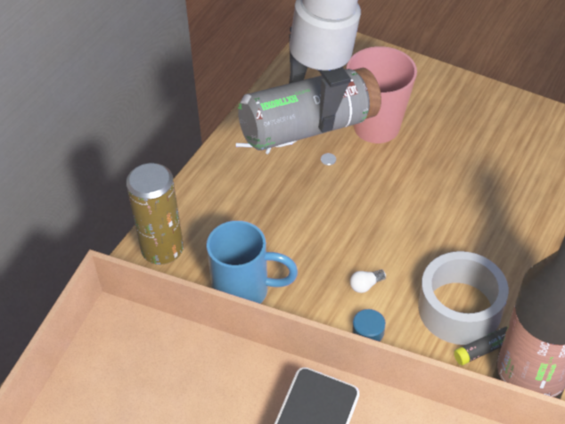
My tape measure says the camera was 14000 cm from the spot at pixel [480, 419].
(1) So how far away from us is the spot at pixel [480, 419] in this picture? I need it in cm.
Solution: I think there's been a mix-up: it looks like 102.2 cm, not 14000 cm.
